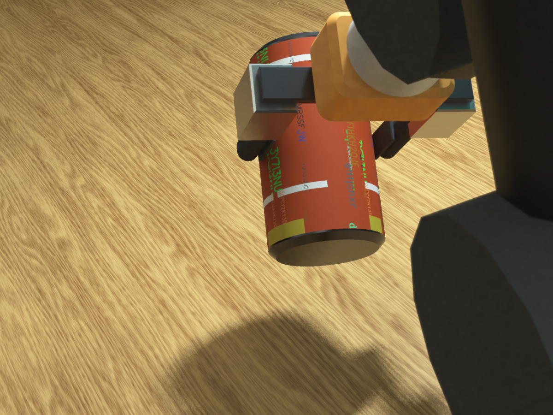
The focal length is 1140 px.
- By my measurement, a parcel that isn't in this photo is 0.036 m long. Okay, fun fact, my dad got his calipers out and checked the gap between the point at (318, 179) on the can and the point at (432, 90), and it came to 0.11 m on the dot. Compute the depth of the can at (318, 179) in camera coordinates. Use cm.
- 63.4 cm
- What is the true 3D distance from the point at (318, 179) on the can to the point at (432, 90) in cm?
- 11 cm
